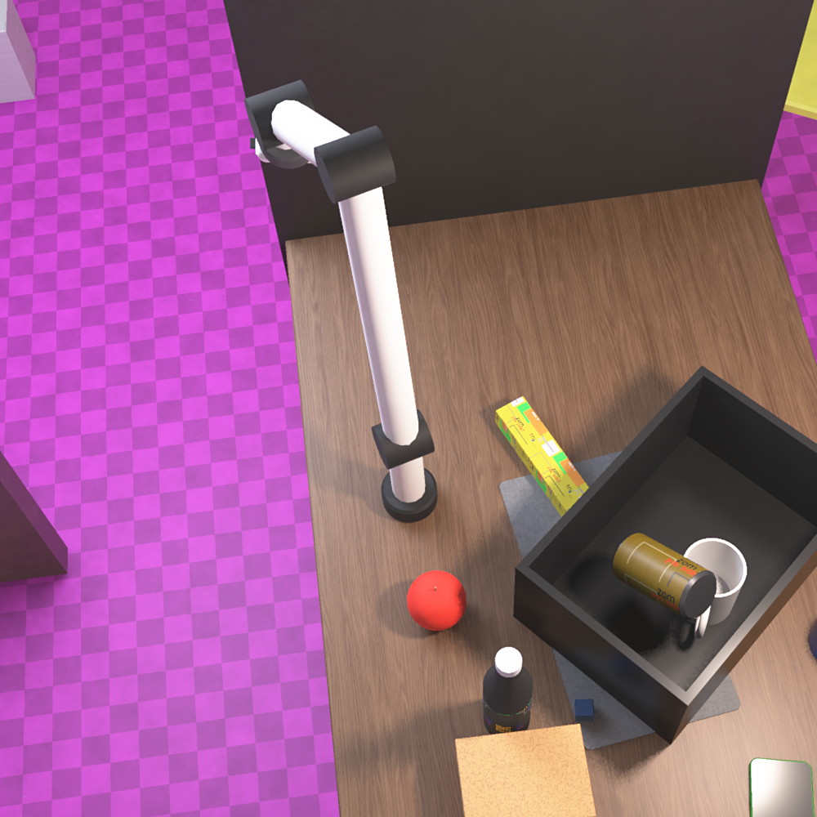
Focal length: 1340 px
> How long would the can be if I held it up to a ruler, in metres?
0.13 metres end to end.
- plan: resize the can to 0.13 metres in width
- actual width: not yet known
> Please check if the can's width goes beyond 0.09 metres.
no
